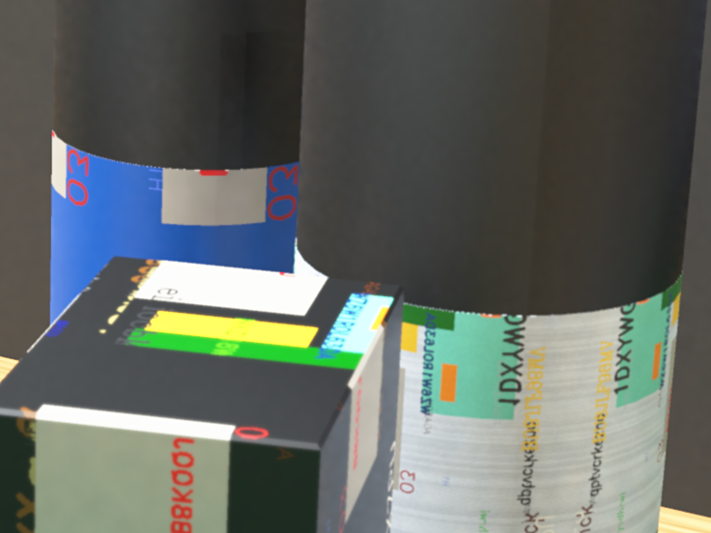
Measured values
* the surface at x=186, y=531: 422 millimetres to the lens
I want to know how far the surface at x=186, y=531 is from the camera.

422 millimetres

